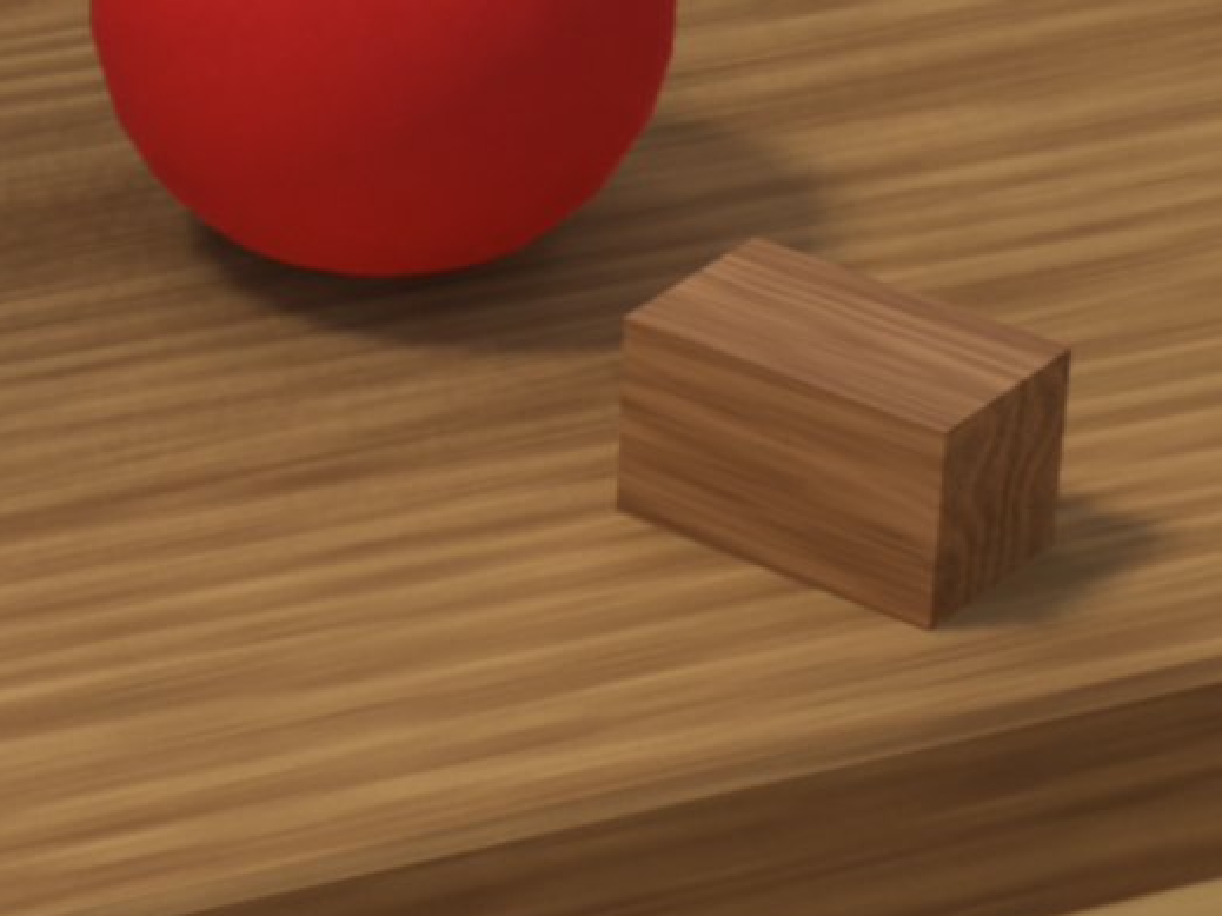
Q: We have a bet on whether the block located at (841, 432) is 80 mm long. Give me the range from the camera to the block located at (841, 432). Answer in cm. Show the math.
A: Physical size ≈ 5.1 cm
Opposite edges: (623, 358), (1057, 508)
Size in pixels = √((1057 − 623)² + (508 − 358)²) = 459 px
Focal length ≈ 5460 px
Depth = focal length × physical size ÷ size in pixels = 5460 × 5.1 ÷ 459 = 60.7 cm
